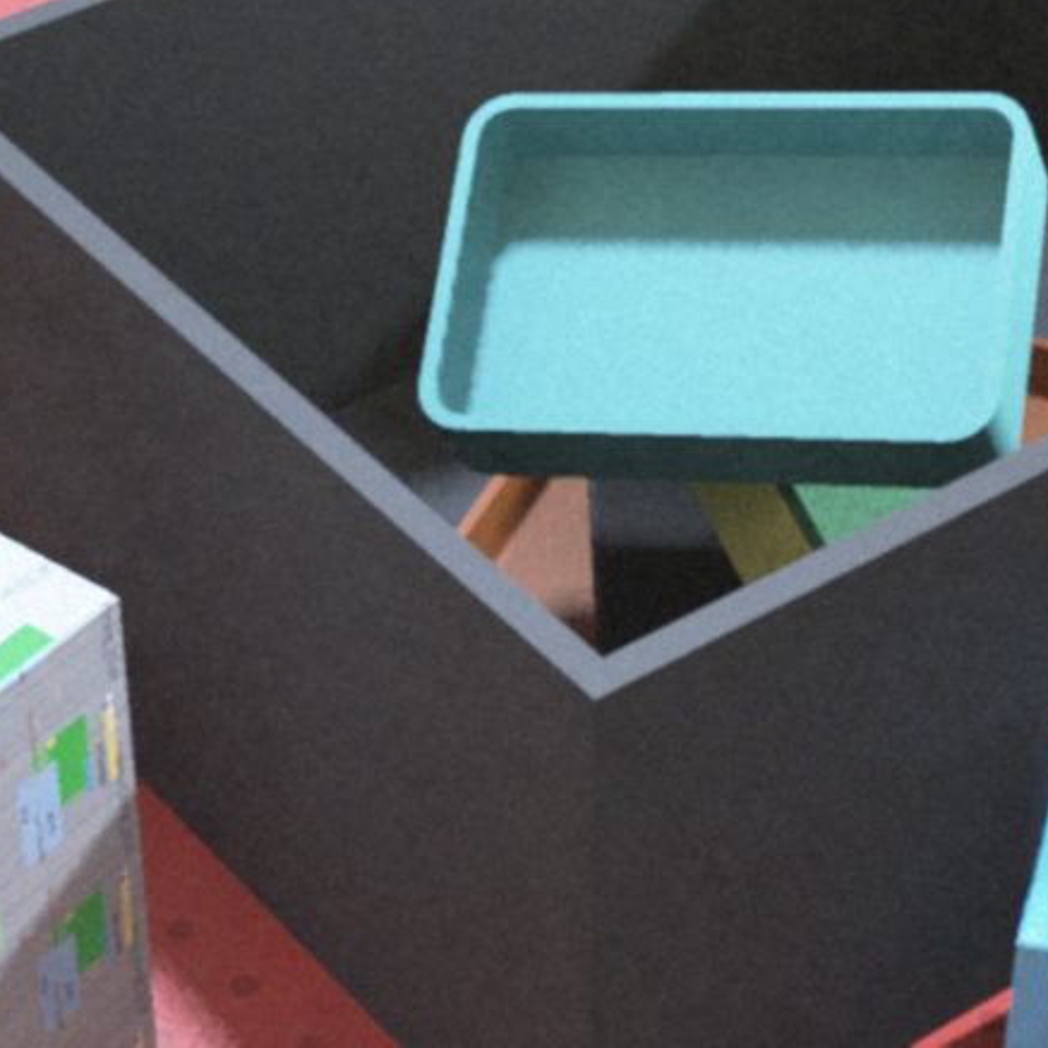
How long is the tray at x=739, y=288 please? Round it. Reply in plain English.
I'd put the tray at x=739, y=288 at 15 cm.
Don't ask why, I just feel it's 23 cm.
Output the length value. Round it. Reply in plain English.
It's about 15 cm long.
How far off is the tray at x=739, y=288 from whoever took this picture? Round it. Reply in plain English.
98 cm.
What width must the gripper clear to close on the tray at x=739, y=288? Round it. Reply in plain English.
roughly 10 cm
